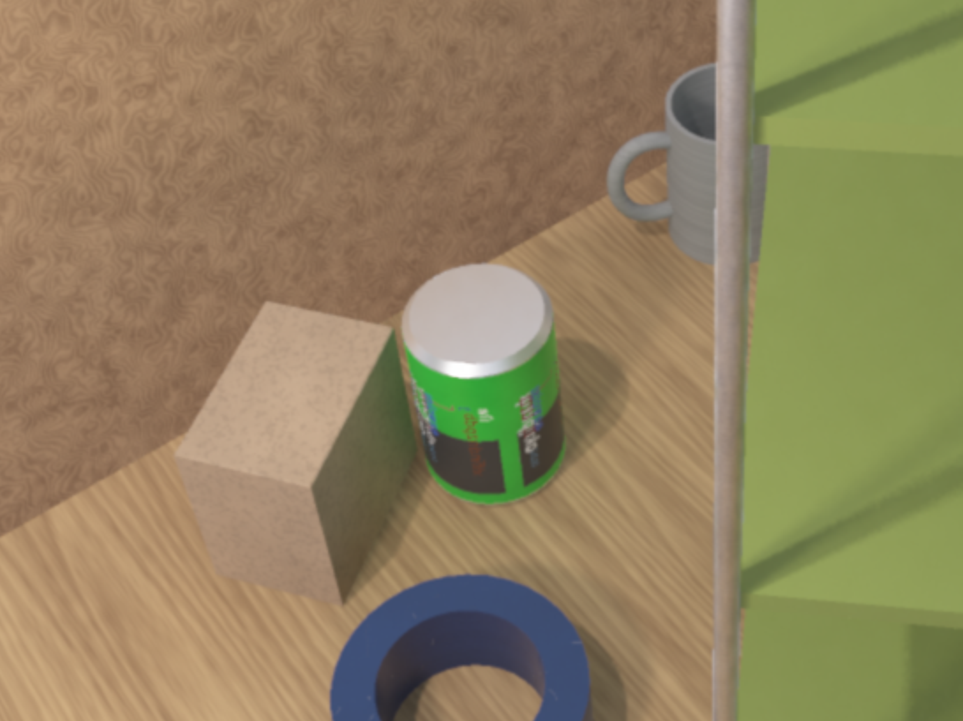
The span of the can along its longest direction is 0.125 m.
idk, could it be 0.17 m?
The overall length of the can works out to 0.125 m.
